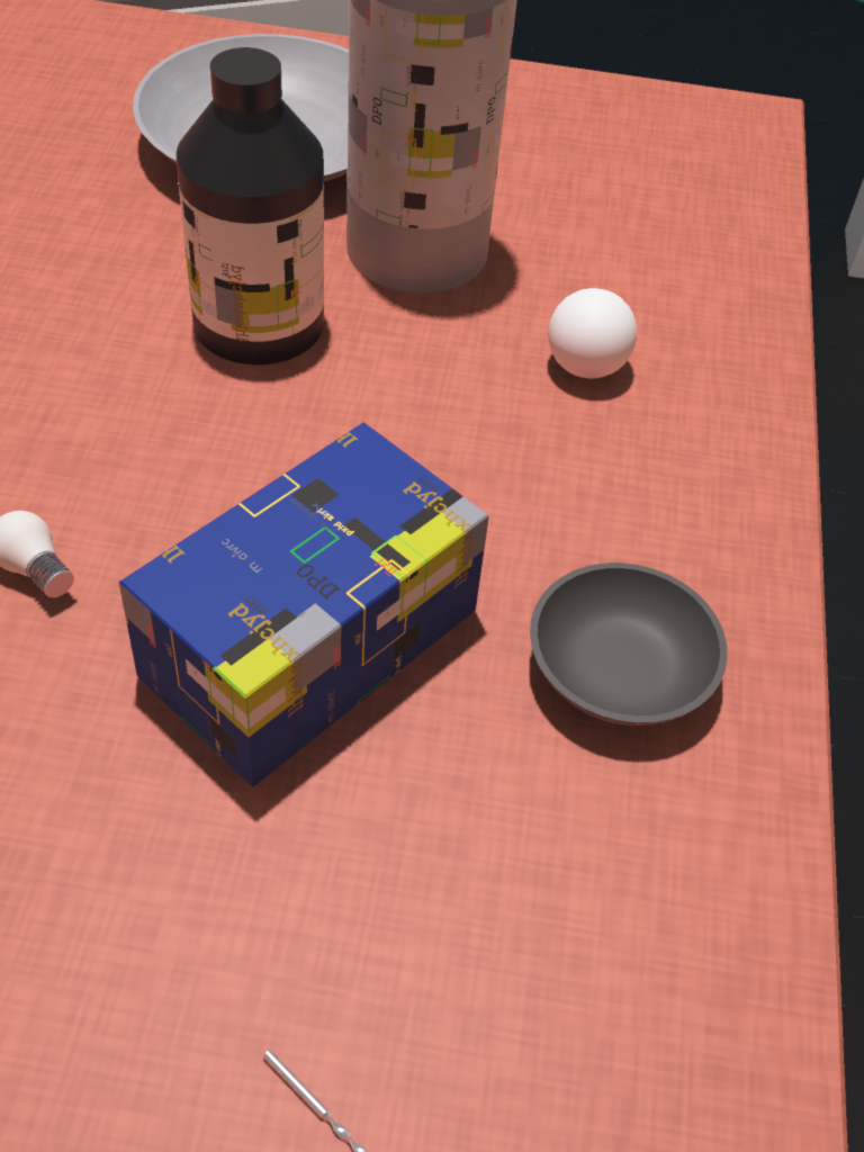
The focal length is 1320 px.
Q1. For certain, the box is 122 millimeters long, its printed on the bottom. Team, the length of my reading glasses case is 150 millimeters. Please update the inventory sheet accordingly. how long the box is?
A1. 122 millimeters

